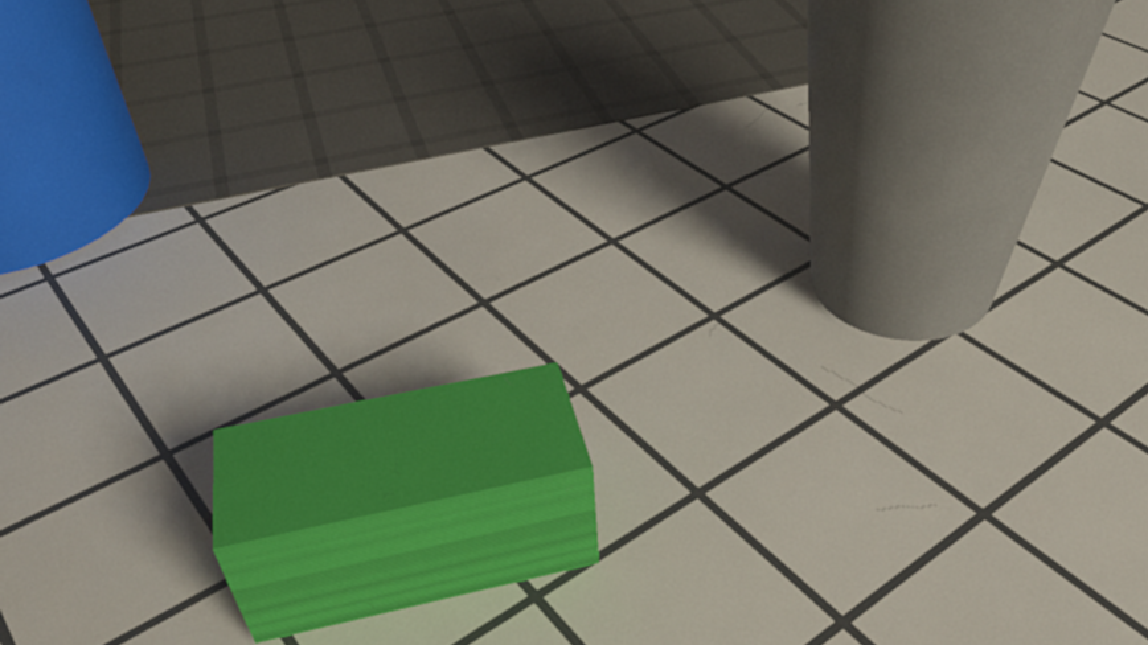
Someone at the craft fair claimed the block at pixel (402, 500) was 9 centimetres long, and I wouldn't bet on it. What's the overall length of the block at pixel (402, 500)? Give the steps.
Depth ≈ 20.9 cm
Endpoints: (212, 542), (587, 454)
Span in the image = √((587 - 212)² + (542 - 454)²) = 385 px
Focal length ≈ 1080 px
Actual span = depth × span in the image / focal length = 20.9 × 385 / 1080 = 7.5 cm
